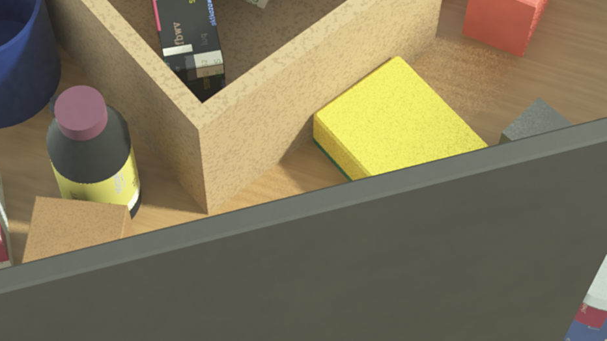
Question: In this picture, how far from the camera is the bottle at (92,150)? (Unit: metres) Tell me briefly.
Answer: Depth: 0.825 m.

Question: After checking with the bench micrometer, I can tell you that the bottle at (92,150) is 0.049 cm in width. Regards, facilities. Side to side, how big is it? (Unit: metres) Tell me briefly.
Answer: That 0.049 cm doesn't fit this picture. I'd estimate 0.049 m.

